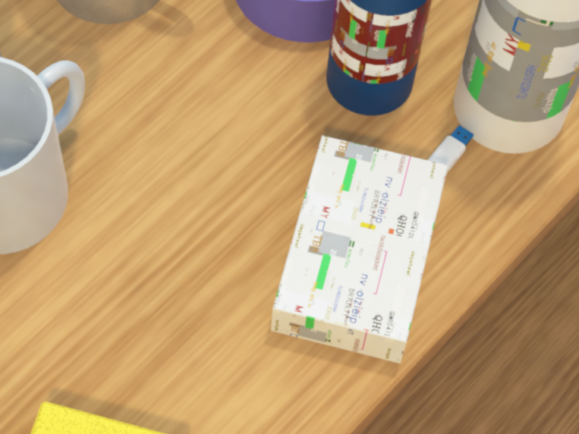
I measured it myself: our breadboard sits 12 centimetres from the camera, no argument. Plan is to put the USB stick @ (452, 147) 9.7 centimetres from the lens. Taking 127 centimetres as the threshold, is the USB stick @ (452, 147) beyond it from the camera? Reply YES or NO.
NO

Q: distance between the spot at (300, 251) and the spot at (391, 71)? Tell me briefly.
I'd say 13.6 centimetres.

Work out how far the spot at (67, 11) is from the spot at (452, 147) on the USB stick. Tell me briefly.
~28.6 centimetres

